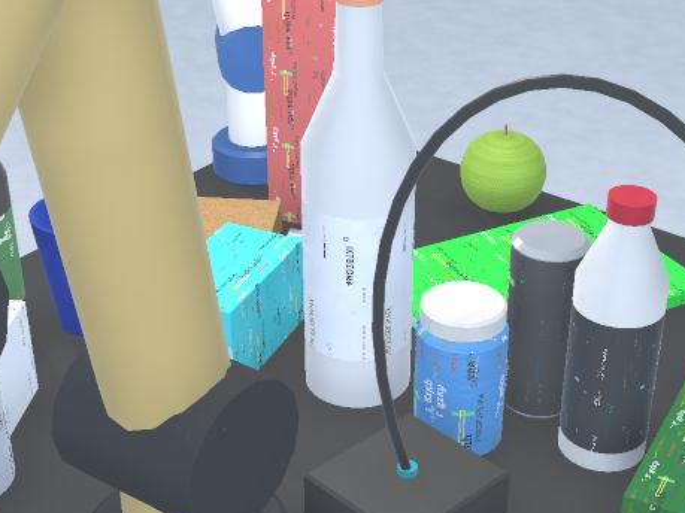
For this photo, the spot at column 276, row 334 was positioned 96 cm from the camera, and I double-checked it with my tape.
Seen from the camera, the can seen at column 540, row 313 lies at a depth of 84.2 cm.
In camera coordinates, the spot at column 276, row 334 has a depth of 96 cm.
